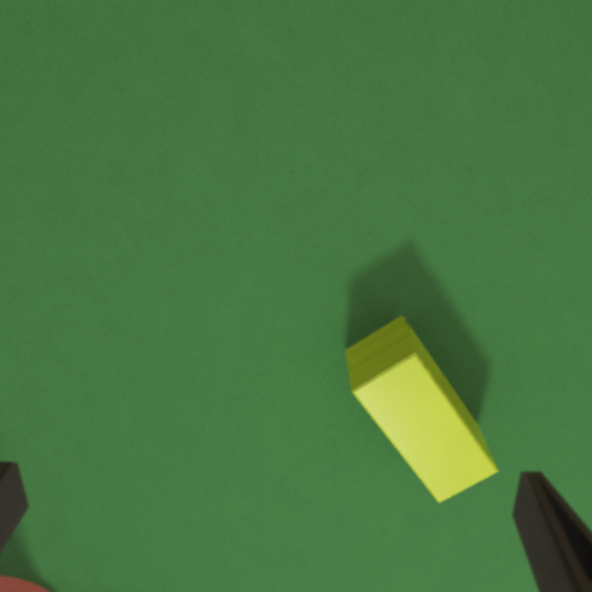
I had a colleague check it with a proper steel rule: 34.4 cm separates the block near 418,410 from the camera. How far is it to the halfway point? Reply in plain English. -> It works out to 17.2 cm.
